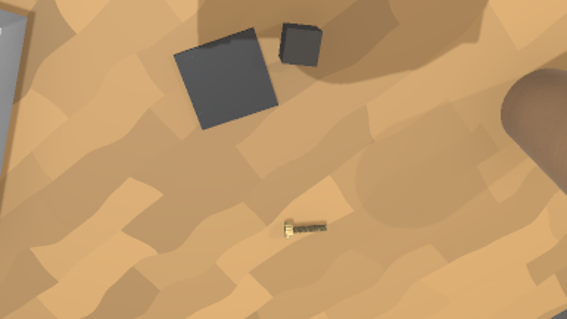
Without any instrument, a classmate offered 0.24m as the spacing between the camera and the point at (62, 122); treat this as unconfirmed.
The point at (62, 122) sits 0.323m from the camera.
